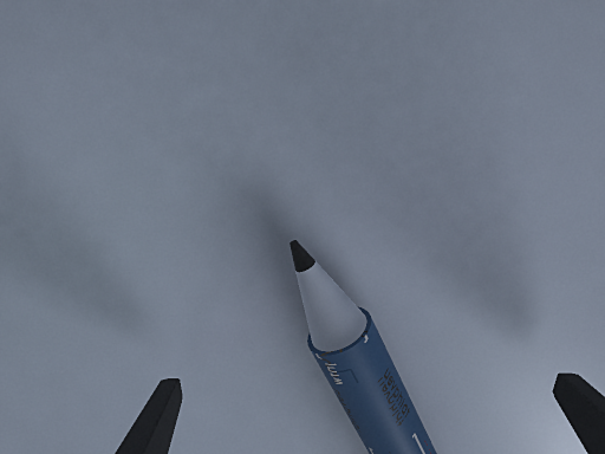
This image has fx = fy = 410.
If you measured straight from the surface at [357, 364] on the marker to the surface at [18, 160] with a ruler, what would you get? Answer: 9.6 centimetres
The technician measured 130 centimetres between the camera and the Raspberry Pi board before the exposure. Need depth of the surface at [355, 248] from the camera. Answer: 10.9 centimetres
